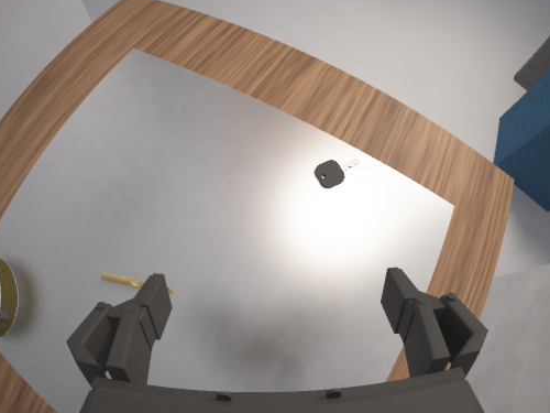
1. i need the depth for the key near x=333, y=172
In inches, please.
11 inches
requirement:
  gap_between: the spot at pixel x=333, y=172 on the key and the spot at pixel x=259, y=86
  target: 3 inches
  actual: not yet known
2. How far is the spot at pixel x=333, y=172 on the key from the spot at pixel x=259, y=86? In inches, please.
5 inches
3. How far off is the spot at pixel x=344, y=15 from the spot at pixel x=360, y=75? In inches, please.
17 inches
